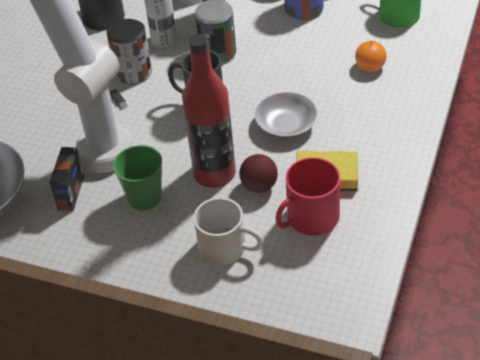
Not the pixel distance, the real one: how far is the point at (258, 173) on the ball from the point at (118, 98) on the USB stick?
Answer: The distance is about 0.37 metres.
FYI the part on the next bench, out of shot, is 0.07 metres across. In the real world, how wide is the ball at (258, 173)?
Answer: Maybe 0.06 metres.
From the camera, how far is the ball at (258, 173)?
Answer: Its depth is about 1.58 metres.
